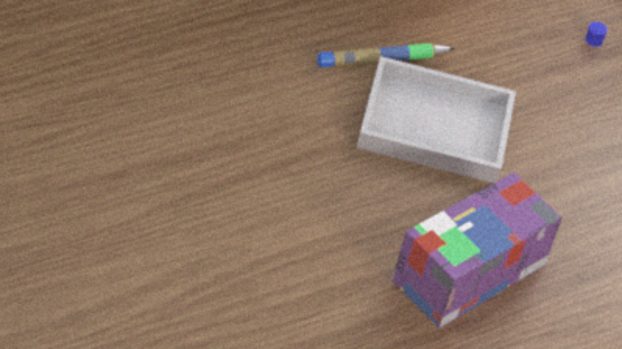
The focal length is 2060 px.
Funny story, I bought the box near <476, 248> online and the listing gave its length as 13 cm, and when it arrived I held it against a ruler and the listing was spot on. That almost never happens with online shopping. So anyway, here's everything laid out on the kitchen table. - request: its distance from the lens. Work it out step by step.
Real span = 13.0 cm, as given
Endpoints: (404, 291), (548, 204)
Apparent span = sqrt((548 - 404)^2 + (291 - 204)^2) = 168 px
Depth = focal length * real span / apparent span = 2060 * 13.0 / 168 = 159.4 cm
